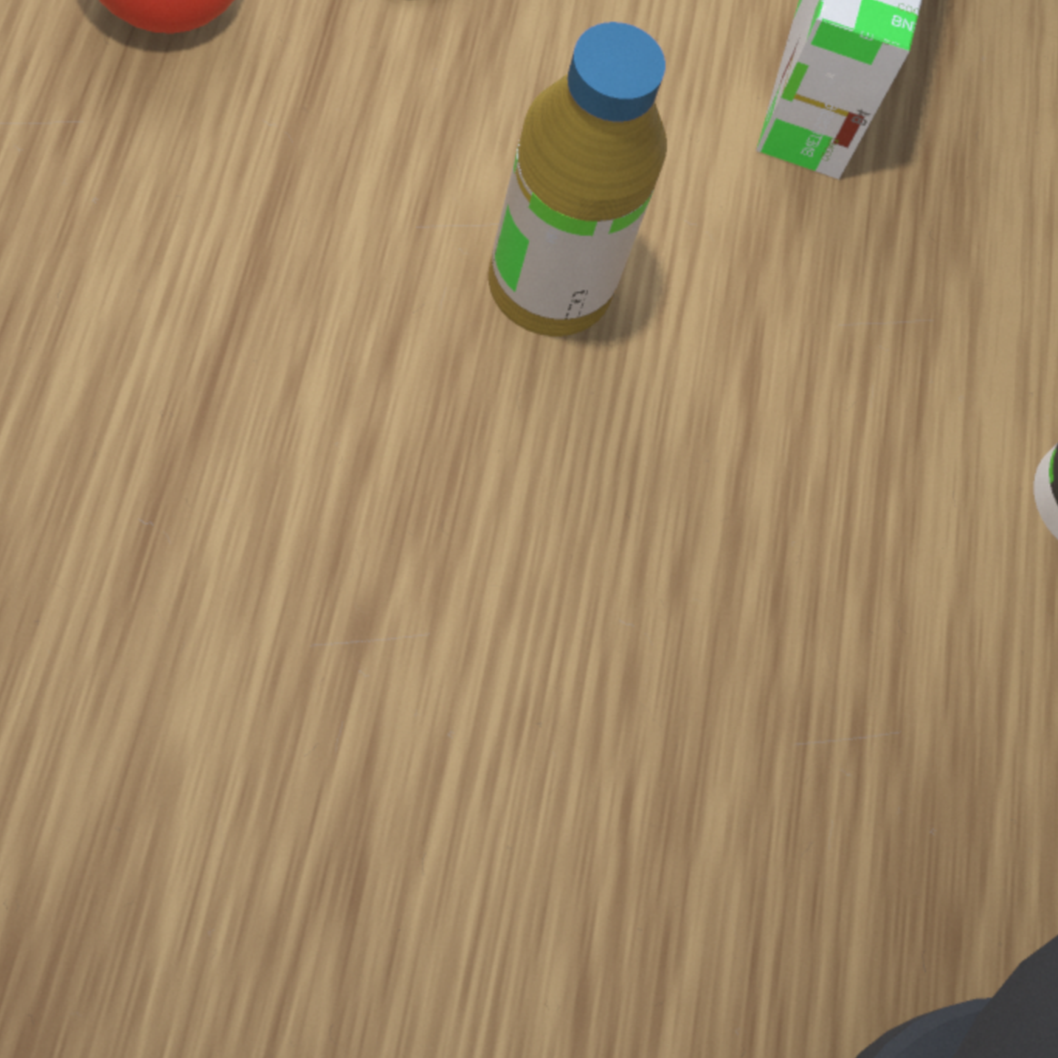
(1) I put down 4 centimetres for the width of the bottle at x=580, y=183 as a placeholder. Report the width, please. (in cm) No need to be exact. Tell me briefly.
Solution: roughly 5 centimetres
